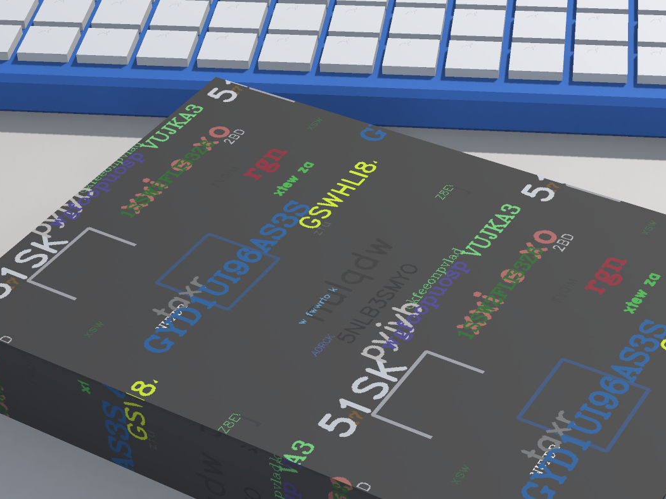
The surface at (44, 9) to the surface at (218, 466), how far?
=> 0.217 metres
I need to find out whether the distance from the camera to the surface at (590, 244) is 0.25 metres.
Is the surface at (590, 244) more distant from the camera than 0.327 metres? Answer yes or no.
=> Yes
